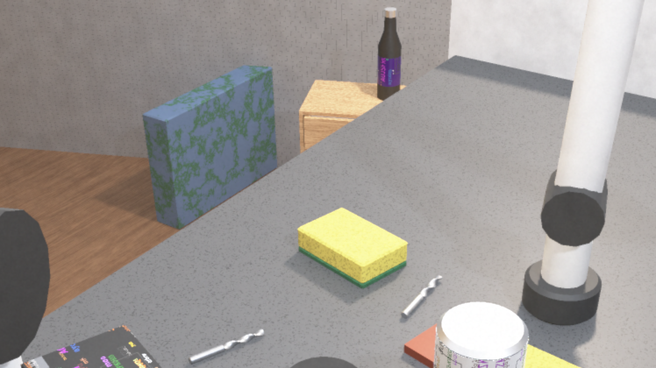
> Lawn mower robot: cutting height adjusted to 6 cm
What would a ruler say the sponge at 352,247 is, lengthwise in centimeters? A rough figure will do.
11
